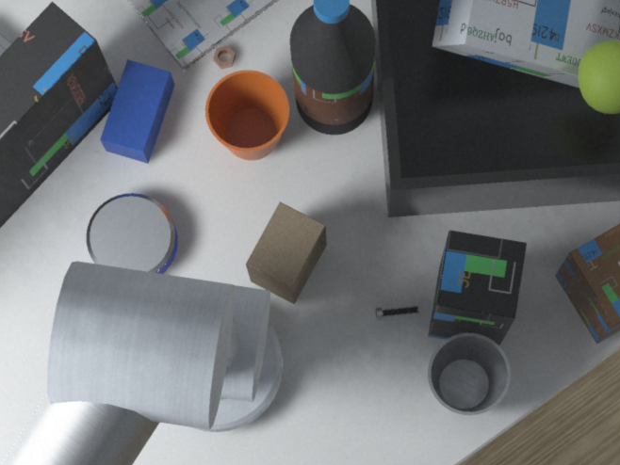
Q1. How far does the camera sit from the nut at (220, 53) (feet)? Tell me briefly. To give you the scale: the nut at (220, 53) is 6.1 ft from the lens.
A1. The depth is 6.1 ft.

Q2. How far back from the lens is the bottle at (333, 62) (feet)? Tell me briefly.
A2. Depth: 5.4 ft.

